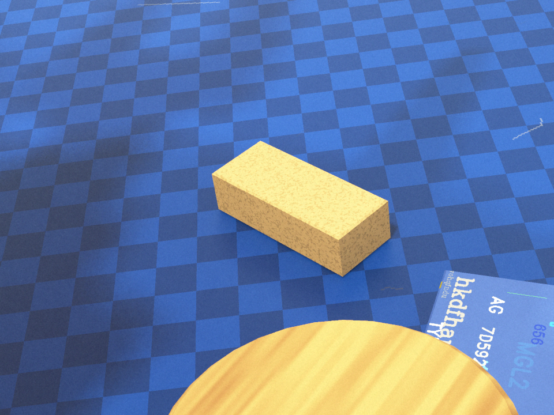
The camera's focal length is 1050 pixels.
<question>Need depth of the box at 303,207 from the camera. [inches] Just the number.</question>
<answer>16.4</answer>
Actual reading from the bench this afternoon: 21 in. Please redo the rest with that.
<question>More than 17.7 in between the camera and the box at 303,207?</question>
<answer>yes</answer>
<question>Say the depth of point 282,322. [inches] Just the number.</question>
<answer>20</answer>
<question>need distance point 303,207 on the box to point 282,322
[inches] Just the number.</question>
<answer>2.5</answer>
